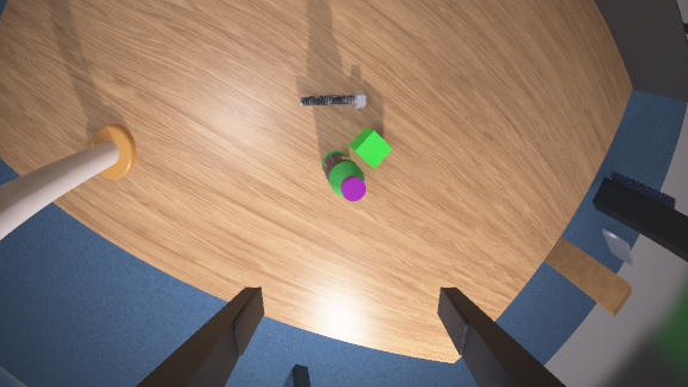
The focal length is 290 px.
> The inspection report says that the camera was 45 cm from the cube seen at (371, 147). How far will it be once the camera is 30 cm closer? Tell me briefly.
That would be 15 cm.
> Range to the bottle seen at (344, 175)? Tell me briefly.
The bottle seen at (344, 175) is at a depth of 38.6 cm.
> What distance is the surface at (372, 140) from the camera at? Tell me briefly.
The surface at (372, 140) sits 44.6 cm from the camera.
